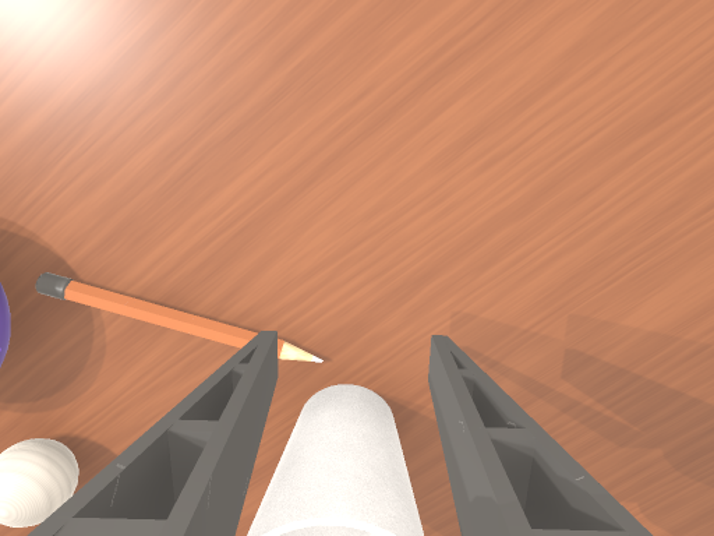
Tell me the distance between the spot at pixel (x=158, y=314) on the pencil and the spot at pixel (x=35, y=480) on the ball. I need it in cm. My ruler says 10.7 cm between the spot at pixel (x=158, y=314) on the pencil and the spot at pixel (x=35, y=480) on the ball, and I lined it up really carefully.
10.7 centimeters.

